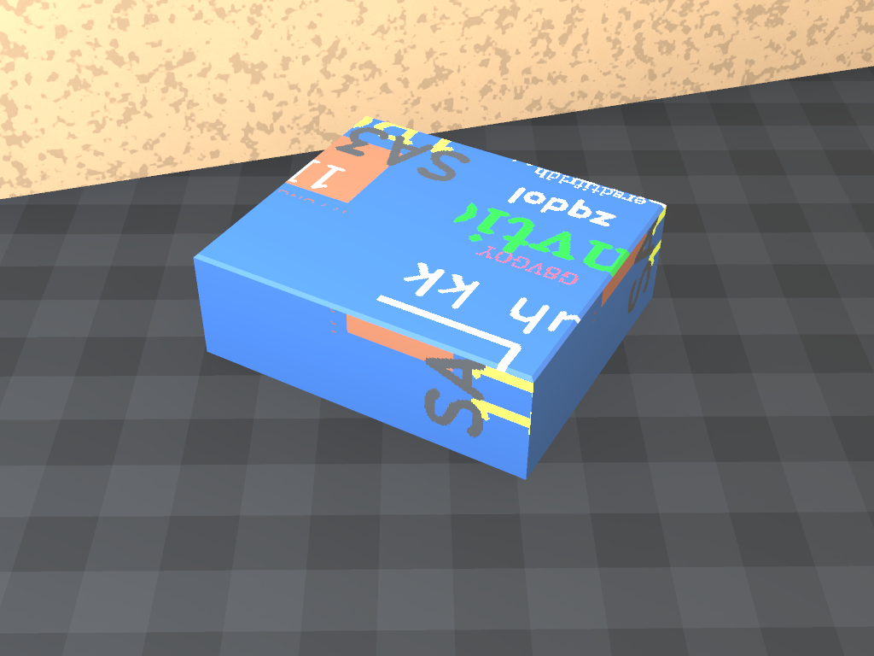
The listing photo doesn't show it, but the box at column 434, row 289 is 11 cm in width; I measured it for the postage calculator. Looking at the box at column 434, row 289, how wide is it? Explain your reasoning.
Physical span = 11.0 cm (from the question)
Answer: 11.0 cm
